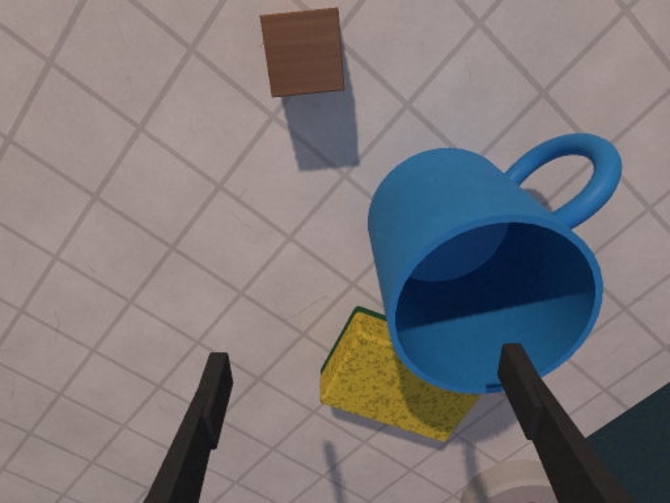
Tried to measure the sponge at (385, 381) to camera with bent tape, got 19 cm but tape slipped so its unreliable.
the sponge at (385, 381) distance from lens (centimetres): 28
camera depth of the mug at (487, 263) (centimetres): 28
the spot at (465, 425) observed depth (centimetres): 35
